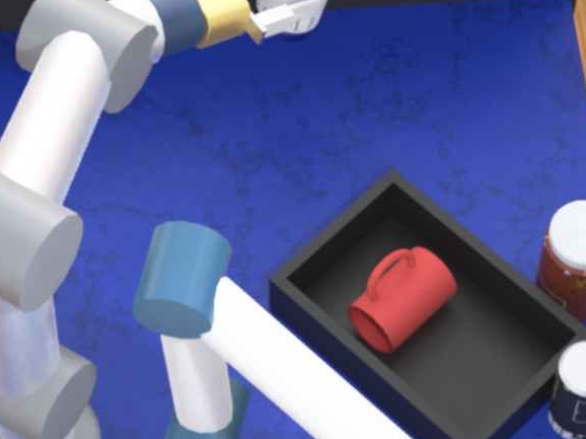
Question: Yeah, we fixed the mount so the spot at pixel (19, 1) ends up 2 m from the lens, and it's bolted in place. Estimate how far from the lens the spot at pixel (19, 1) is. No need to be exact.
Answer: 2 m

